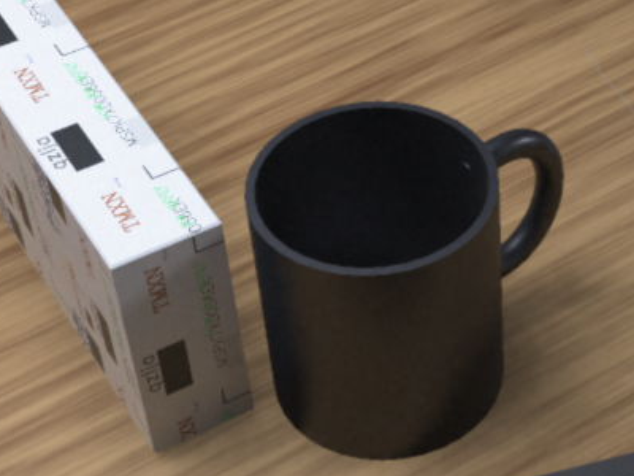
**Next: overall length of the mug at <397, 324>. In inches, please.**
4.5 inches

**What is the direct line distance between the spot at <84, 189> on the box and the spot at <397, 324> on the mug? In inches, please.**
4.1 inches

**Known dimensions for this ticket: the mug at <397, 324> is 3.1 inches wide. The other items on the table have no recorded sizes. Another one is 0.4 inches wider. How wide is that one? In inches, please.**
3.5 inches

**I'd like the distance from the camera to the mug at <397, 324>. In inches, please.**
22.5 inches

